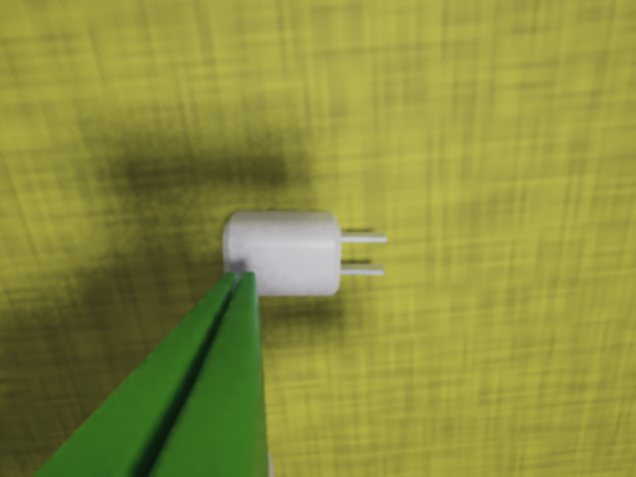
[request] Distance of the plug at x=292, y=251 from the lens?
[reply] About 0.124 m
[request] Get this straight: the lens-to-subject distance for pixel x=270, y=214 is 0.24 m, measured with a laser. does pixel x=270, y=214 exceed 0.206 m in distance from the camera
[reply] Yes
